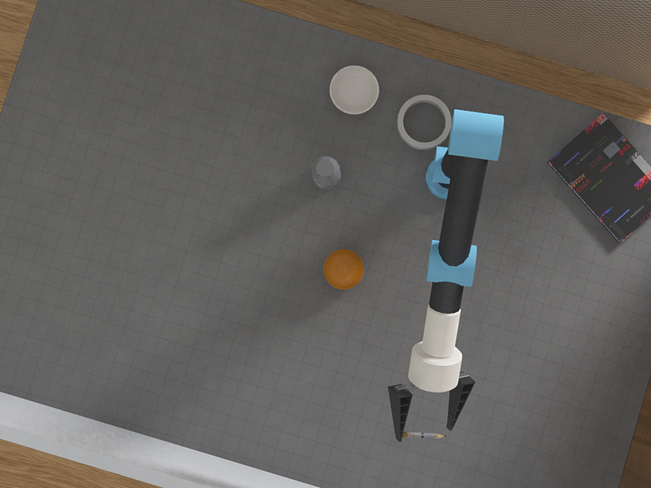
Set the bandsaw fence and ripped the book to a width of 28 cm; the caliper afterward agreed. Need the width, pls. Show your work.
Actual size = 28.0 cm (as stated)
There's nothing to calculate: the width is 28.0 cm.
